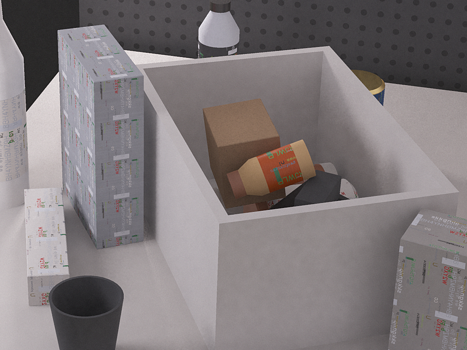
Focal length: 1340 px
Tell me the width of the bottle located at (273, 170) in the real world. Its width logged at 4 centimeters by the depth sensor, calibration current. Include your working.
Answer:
True size ≈ 4.0 cm, as given
No estimate is needed, so the answer is 4.0 cm.
